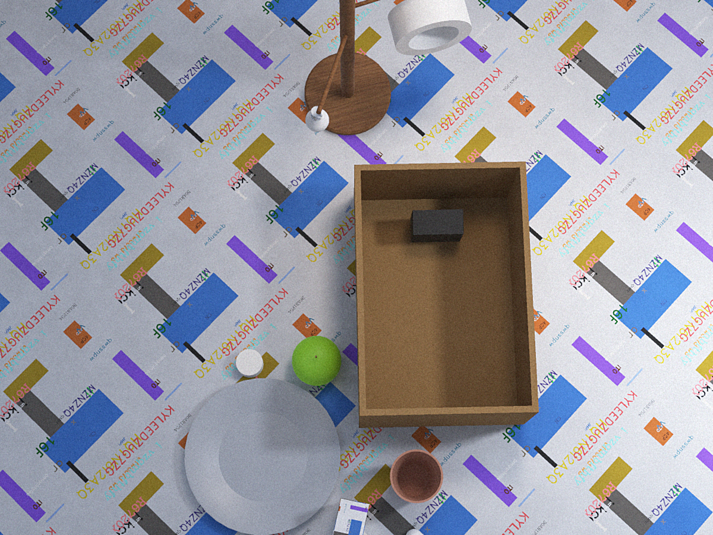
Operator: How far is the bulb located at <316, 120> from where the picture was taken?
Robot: Approx. 1.89 m.
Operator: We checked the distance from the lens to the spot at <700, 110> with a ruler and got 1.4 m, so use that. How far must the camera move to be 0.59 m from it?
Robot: 0.81 m.
